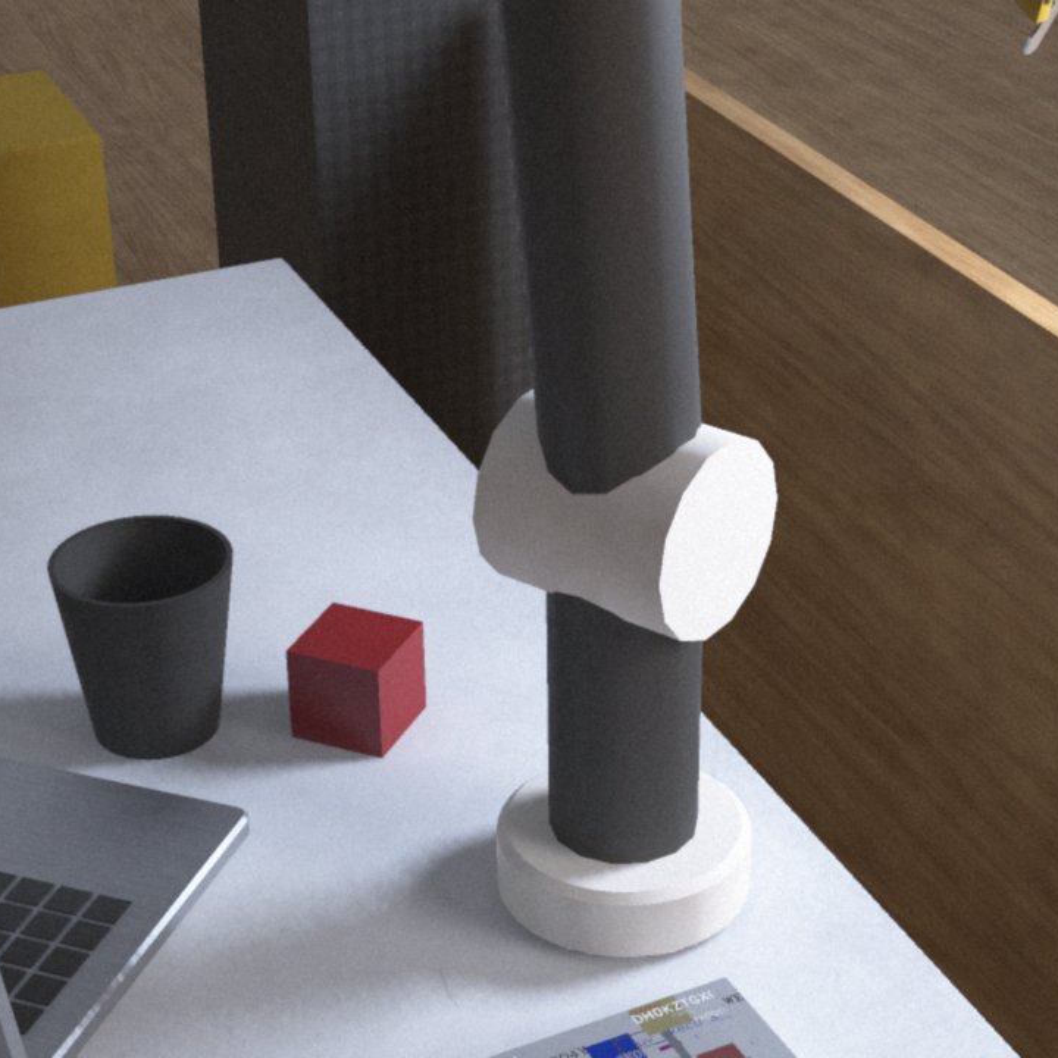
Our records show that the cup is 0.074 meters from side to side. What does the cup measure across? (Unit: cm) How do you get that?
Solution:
Real span ≈ 7.4 cm (from the question)
Answer: 7.4 cm
